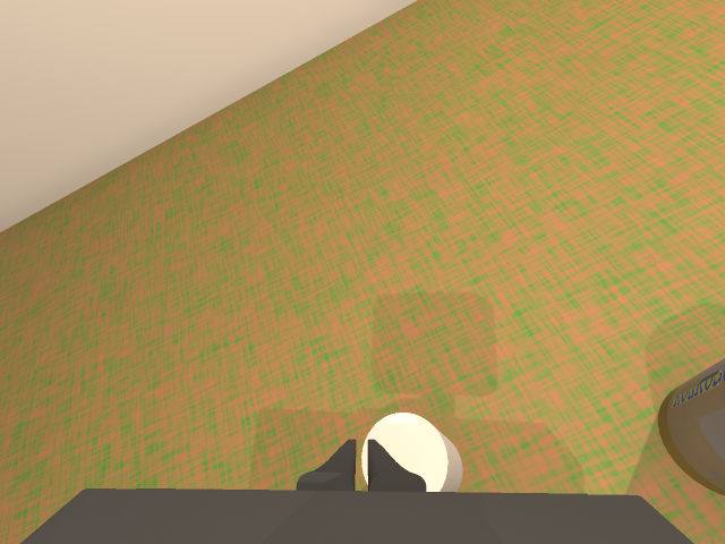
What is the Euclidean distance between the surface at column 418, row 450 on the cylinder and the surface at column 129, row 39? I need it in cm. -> 52.2 cm
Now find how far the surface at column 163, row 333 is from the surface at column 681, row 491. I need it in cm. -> 39.6 cm
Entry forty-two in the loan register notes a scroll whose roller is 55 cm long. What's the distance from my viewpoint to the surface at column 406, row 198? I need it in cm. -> 35 cm
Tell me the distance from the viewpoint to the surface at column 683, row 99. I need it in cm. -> 30.9 cm
